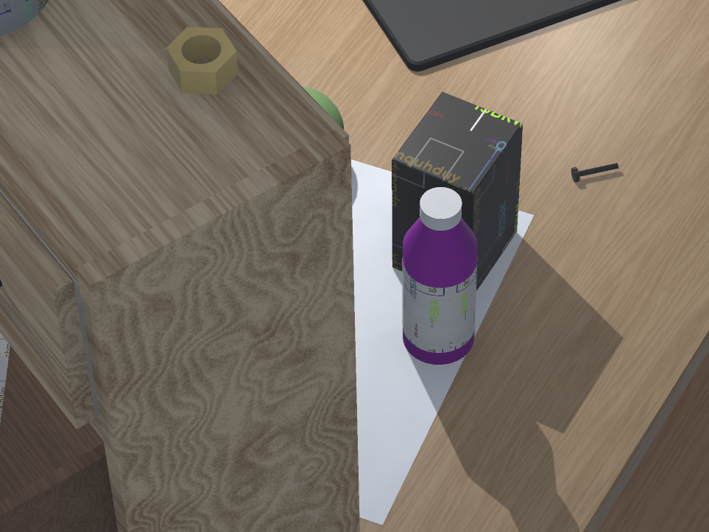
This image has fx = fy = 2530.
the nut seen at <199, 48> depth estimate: 4.4 feet.
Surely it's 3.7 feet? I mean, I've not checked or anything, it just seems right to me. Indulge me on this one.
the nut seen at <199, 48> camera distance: 4.4 feet.
